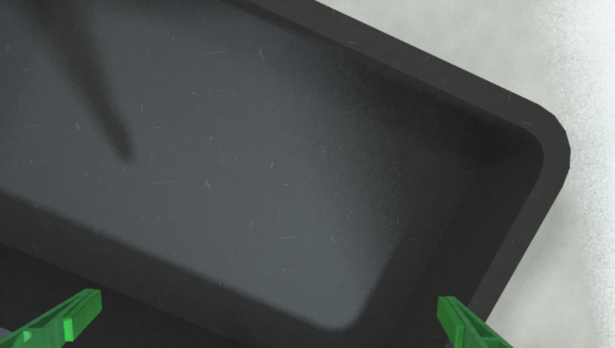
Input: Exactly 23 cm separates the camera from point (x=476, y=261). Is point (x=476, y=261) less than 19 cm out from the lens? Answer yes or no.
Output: No.
